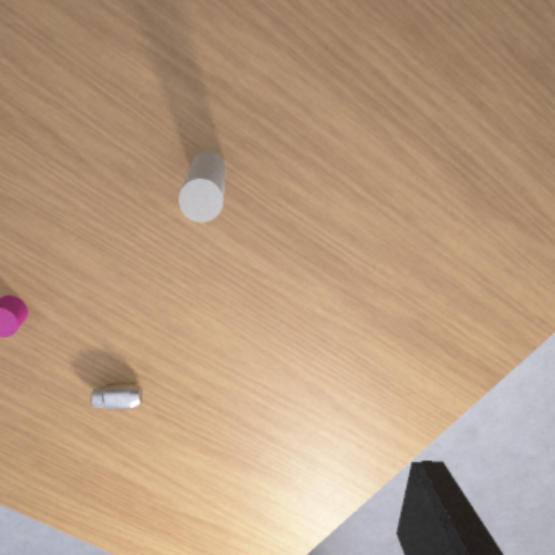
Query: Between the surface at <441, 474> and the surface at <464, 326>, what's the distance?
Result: Around 351 mm, point to point.
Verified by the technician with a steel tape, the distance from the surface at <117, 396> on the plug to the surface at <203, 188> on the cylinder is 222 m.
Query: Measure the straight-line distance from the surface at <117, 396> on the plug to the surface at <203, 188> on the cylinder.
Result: About 222 mm, going by the photo. Is 222 m a typo?
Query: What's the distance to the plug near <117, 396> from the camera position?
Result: About 418 mm from the camera.
